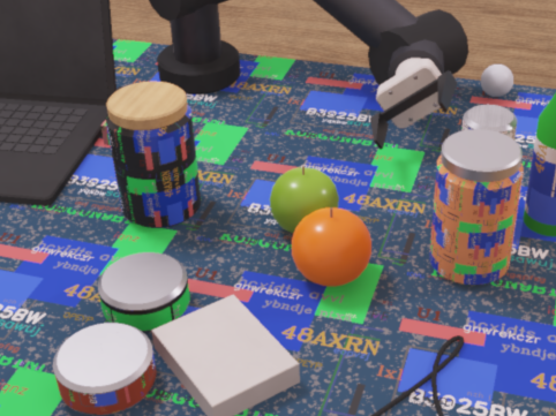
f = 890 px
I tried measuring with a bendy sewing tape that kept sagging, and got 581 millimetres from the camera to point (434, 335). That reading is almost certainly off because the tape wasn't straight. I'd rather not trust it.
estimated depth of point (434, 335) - 821 millimetres
